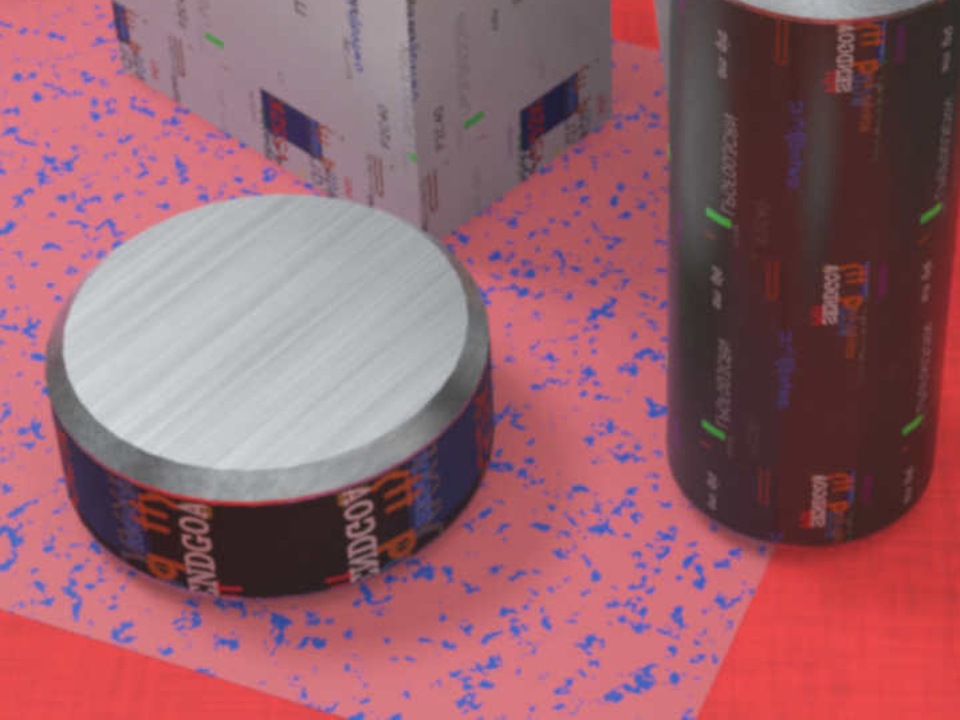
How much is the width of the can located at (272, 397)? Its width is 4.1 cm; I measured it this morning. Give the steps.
Actual size = 4.1 cm (given)
No estimate is needed, so the answer is 4.1 cm.
